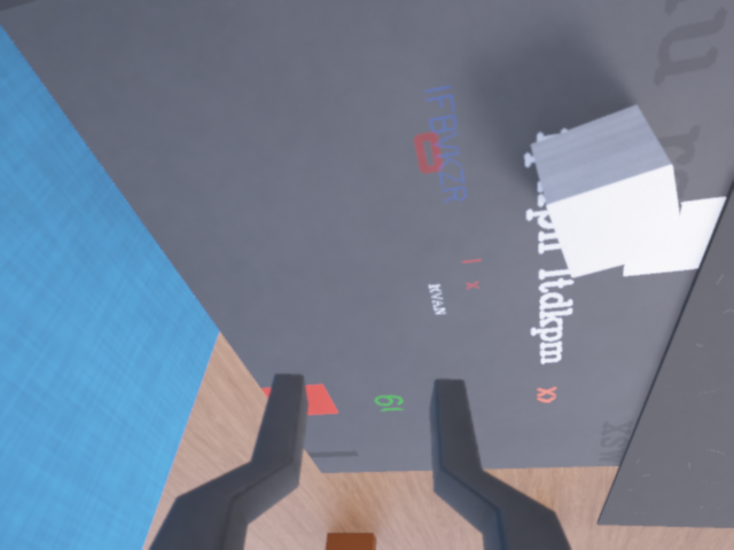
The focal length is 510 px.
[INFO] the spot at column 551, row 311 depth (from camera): 22.8 centimeters
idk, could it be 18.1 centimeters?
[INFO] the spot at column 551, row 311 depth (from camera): 22.8 centimeters
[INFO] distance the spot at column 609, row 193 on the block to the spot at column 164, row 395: 38.9 centimeters
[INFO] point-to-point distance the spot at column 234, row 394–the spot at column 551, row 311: 178.3 centimeters
